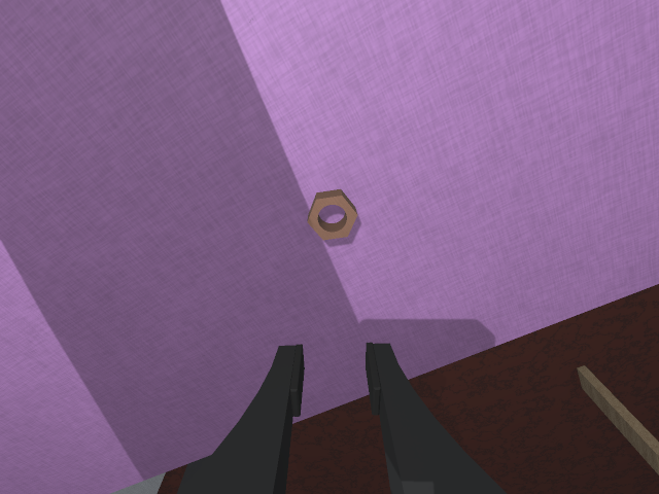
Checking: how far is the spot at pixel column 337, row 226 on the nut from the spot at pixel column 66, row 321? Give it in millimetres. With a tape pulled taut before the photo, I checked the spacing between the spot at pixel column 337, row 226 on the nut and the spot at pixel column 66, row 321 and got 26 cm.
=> 260 mm
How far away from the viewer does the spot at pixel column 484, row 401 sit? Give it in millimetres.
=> about 2080 mm
